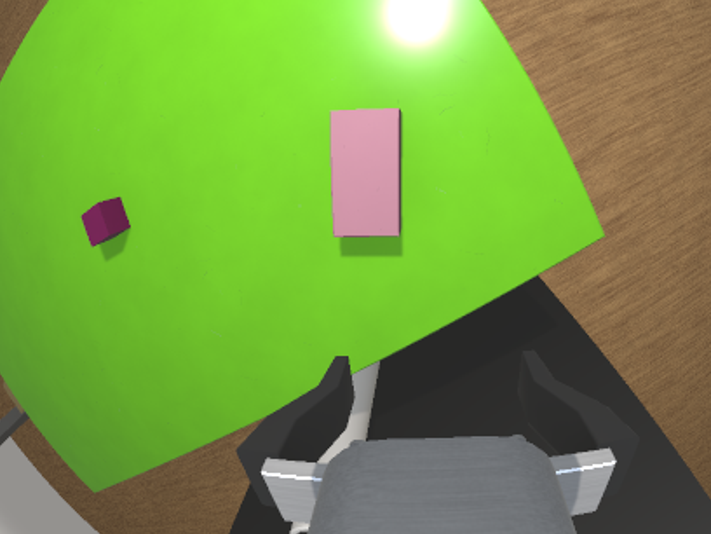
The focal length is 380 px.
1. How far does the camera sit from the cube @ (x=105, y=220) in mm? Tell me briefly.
Estimated at 326 mm.
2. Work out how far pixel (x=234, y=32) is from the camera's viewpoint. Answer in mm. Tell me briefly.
Maybe 284 mm.
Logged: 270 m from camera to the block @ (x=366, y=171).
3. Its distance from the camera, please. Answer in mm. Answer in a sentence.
Roughly 269 mm. The 270 m figure must have the wrong number or unit.
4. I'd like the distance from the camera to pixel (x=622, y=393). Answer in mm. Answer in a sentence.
The camera is 490 mm from pixel (x=622, y=393).
